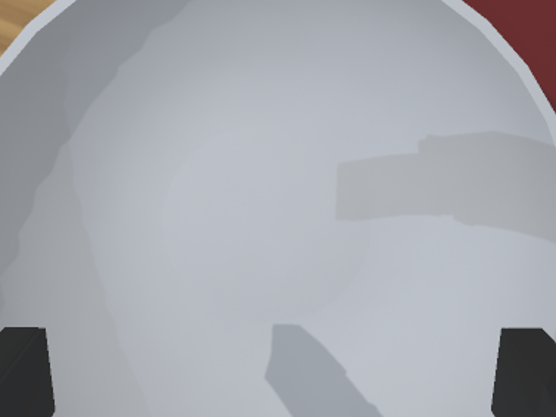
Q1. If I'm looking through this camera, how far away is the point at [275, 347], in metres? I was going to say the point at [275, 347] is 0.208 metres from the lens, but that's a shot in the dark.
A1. 0.227

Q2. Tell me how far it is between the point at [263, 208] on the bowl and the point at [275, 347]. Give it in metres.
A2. 0.056

